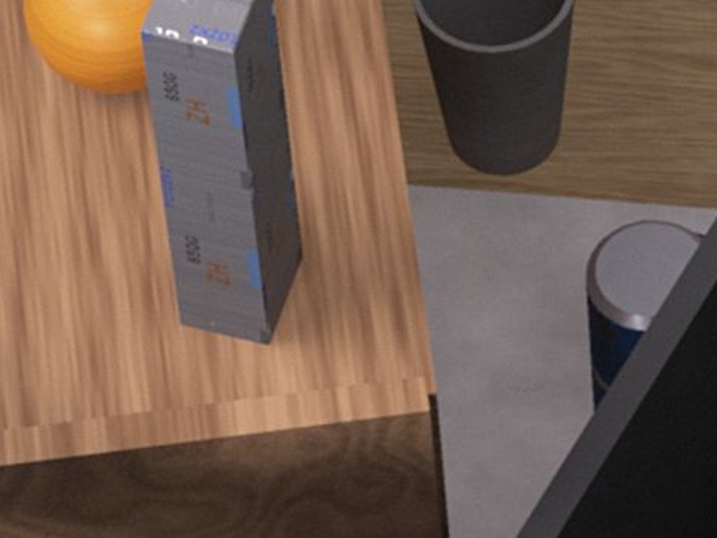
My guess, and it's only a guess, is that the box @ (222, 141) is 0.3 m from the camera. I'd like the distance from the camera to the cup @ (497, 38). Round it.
about 3.5 m
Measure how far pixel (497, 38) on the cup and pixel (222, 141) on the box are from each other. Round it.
about 0.5 m
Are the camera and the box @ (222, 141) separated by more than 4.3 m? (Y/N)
N
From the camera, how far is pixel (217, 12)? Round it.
about 2.9 m
